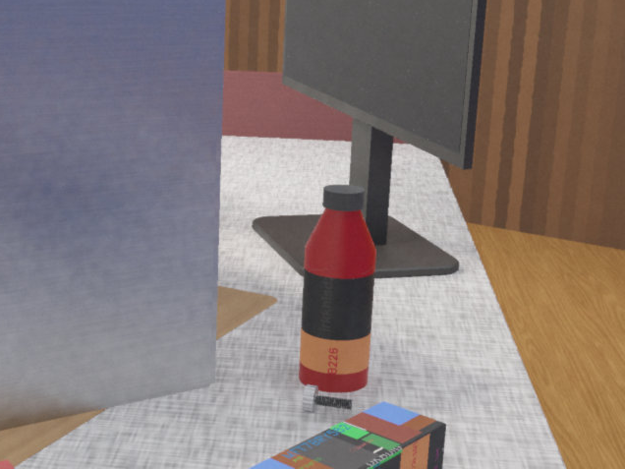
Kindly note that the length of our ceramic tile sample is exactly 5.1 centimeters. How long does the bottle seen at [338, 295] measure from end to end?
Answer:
15.3 centimeters
